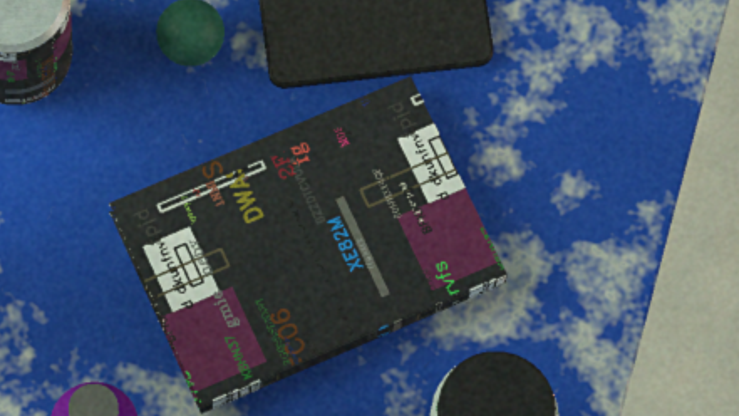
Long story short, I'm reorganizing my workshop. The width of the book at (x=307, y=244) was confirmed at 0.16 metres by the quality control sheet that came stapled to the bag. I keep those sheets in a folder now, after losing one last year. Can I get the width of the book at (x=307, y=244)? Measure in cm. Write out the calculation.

Actual size ~ 16.0 cm, as given
There's nothing to calculate: the width is 16.0 cm.
